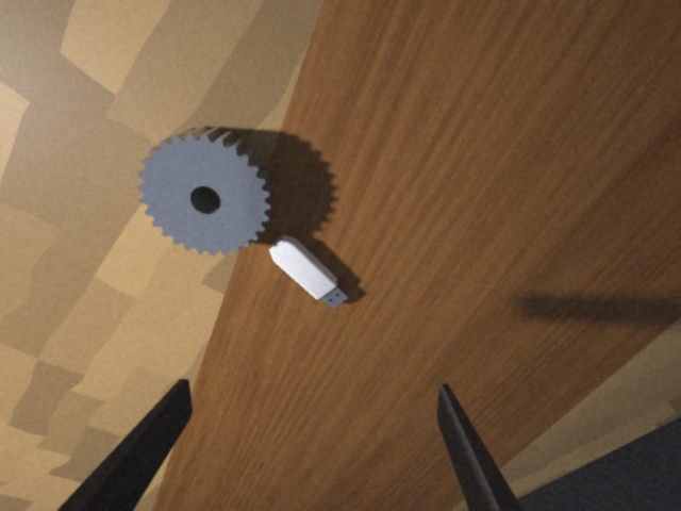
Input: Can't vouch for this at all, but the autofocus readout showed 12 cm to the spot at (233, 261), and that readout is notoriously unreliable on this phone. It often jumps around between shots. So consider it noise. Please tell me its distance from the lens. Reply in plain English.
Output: 18 cm or so.
